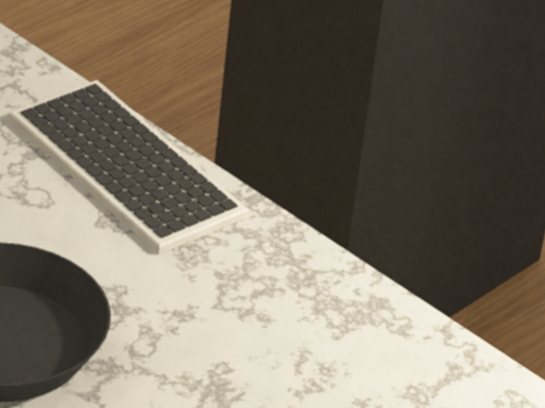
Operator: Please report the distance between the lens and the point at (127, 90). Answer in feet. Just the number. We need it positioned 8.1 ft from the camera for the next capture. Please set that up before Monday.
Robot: 16.2
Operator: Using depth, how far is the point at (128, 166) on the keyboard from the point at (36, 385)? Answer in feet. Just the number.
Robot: 1.4
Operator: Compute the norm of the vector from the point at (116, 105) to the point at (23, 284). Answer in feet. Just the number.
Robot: 1.2
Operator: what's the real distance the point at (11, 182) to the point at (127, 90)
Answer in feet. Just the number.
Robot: 5.1
